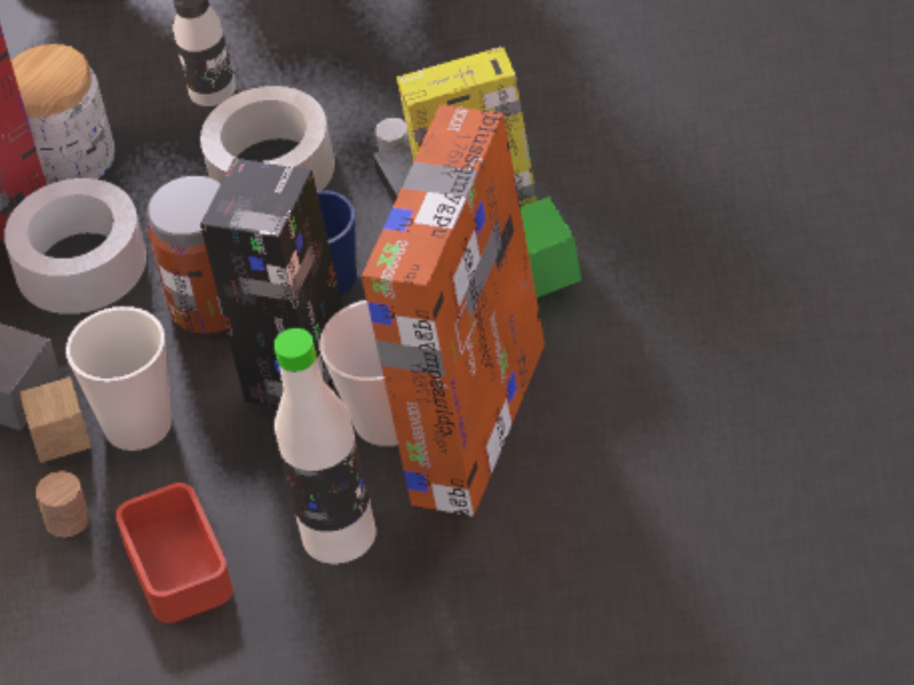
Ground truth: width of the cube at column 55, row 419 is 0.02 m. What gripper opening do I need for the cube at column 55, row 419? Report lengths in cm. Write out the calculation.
Actual size ≈ 2.0 cm (given)
There's nothing to calculate: the width is 2.0 cm.
